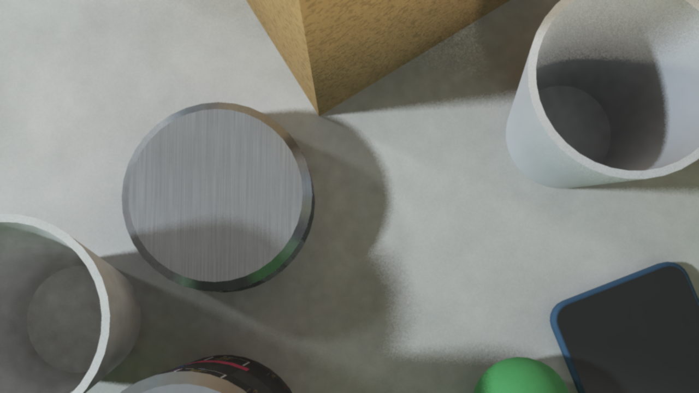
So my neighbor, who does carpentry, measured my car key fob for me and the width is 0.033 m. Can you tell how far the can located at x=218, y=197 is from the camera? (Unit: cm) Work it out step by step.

True span ≈ 8.5 cm
Edge pixels: (122, 189), (314, 205)
Span in pixels = √((314 − 122)² + (205 − 189)²) = 193 px
Focal length ≈ 880 px
Depth = focal length × true span / span in pixels = 880 × 8.5 / 193 = 38.8 cm
